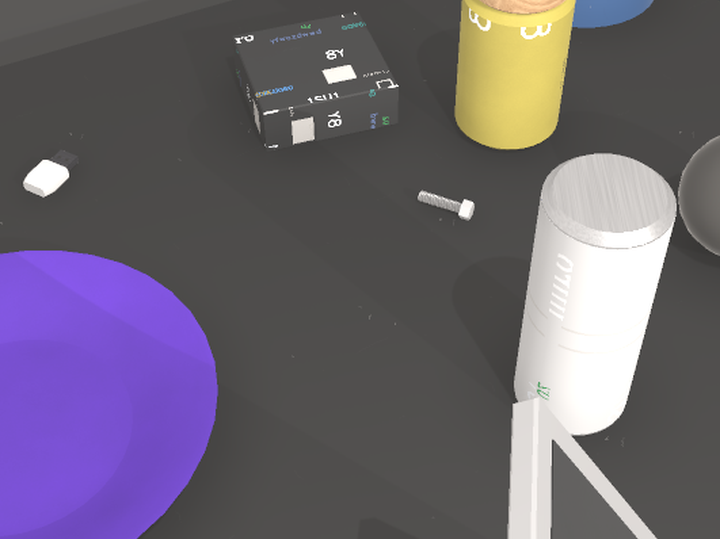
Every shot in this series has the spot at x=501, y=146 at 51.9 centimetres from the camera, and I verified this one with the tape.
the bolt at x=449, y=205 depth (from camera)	49.6 centimetres
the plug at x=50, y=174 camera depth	50.9 centimetres
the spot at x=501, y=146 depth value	51.9 centimetres
